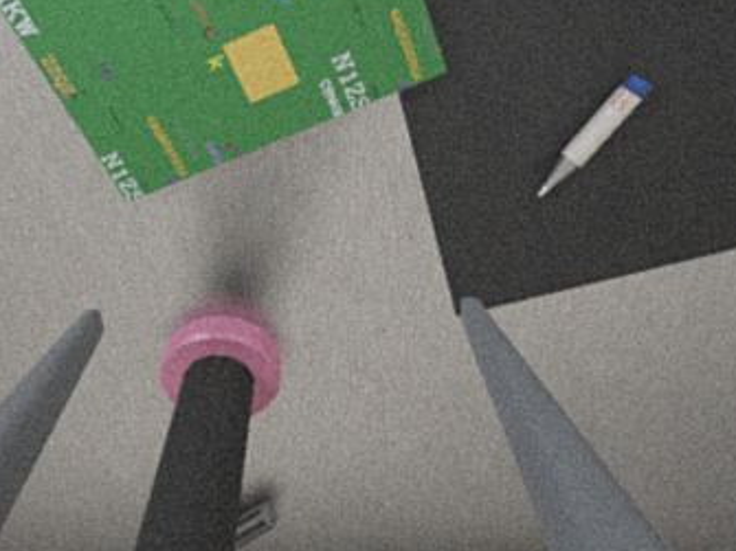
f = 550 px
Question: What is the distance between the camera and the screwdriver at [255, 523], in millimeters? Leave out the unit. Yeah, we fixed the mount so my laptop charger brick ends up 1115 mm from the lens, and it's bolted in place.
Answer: 518

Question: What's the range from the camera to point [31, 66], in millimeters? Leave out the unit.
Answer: 287

